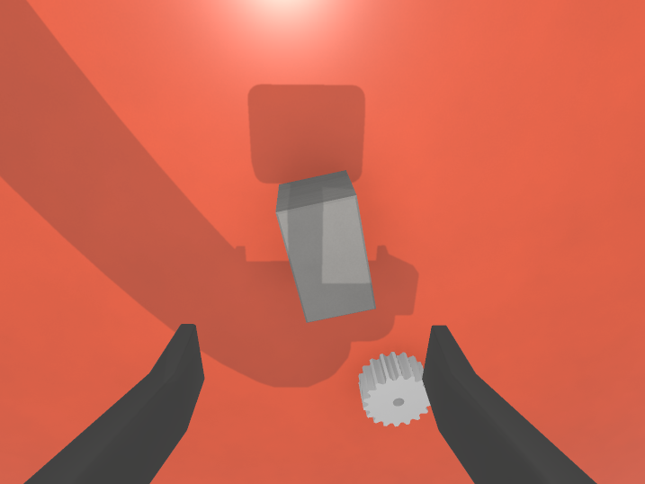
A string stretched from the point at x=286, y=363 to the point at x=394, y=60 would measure 19.4 cm.
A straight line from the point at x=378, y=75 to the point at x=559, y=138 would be 10.3 cm long.
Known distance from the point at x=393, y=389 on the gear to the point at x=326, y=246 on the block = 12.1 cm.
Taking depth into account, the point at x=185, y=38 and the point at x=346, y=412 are 24.9 cm apart.
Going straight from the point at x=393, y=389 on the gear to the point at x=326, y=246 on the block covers 12.1 cm.
